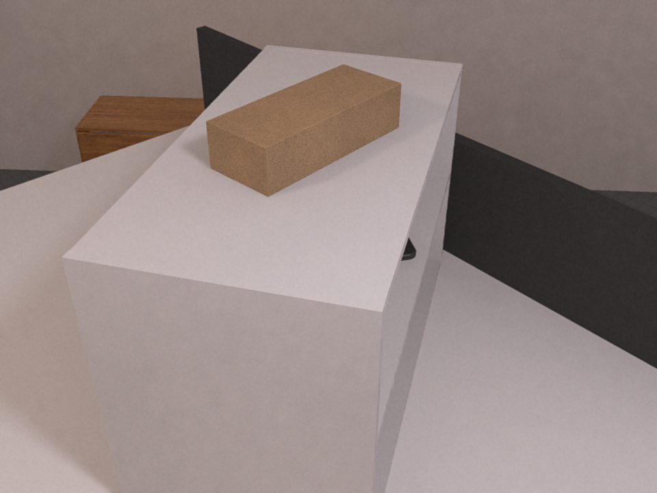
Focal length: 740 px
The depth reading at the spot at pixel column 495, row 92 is 2574mm.
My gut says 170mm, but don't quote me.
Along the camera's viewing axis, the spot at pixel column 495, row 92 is 2574mm out.
